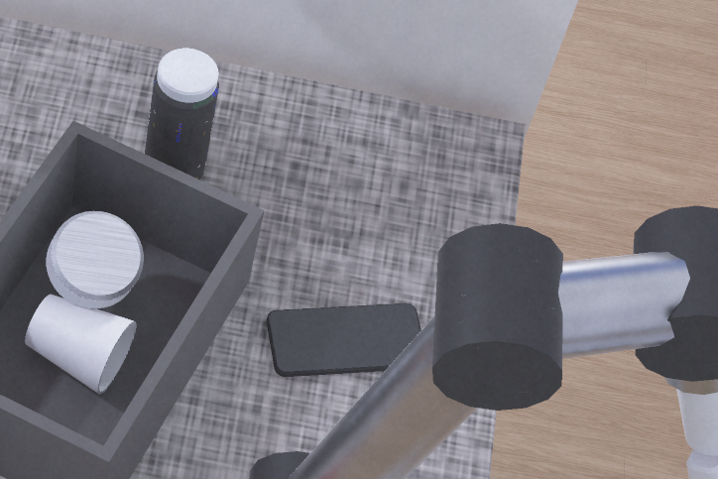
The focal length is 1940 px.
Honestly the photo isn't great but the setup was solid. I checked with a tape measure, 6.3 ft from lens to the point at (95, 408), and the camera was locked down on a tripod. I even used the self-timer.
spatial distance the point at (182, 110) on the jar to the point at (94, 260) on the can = 0.6 ft
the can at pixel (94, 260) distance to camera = 6.2 ft
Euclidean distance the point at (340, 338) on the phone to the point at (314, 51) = 1.3 ft
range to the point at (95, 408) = 6.3 ft
